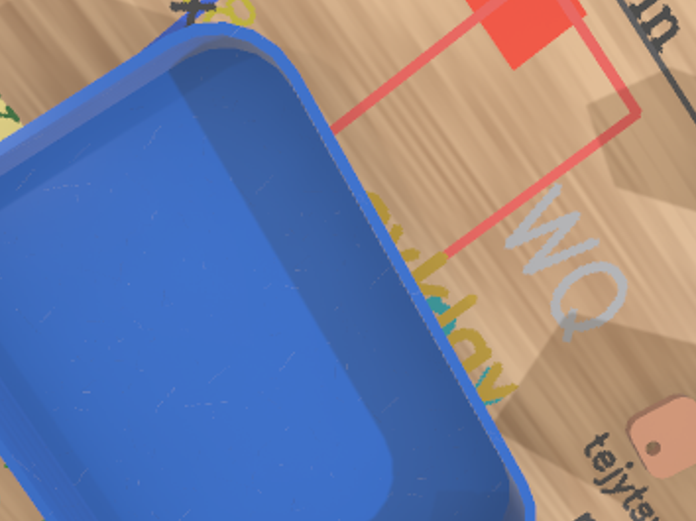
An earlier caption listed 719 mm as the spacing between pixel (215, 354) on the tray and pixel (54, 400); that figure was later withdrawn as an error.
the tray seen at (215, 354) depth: 192 mm
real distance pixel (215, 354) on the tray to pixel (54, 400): 44 mm
